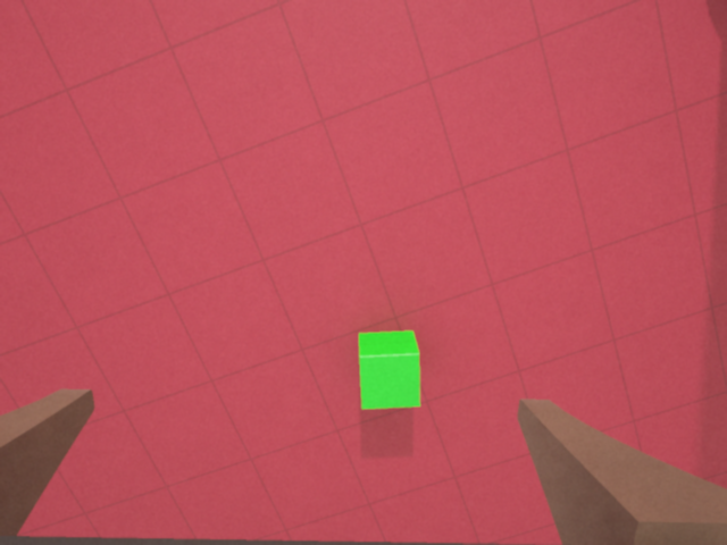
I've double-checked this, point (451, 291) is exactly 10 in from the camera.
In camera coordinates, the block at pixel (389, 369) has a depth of 9 in.
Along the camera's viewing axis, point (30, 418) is 4 in out.
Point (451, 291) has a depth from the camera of 10 in.
